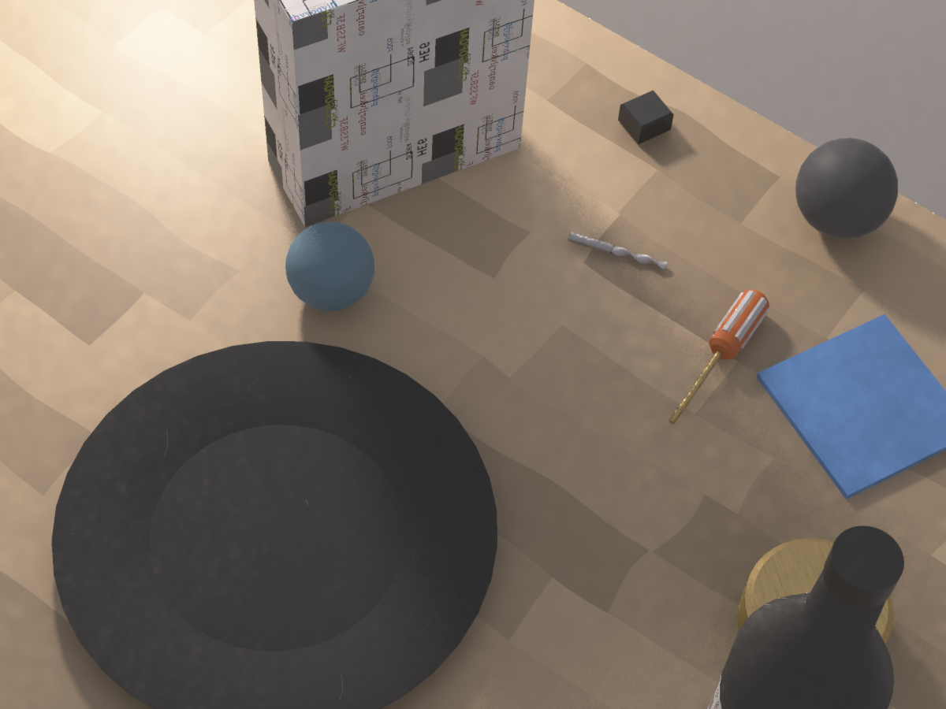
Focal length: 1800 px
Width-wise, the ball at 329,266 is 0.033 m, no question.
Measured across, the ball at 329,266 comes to 0.033 m.
